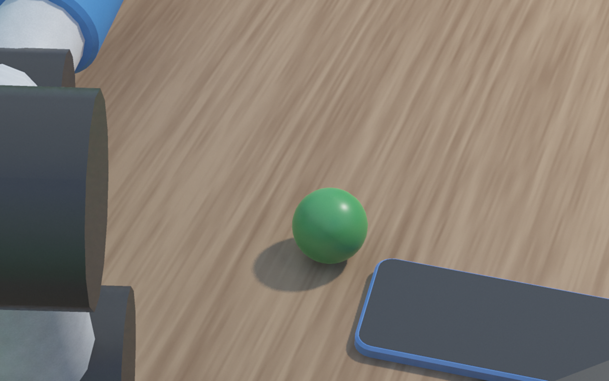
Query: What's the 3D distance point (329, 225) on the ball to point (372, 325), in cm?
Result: 6.1
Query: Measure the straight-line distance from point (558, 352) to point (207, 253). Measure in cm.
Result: 20.6
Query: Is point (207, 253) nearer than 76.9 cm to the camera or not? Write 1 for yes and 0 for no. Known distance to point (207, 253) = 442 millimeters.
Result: 1
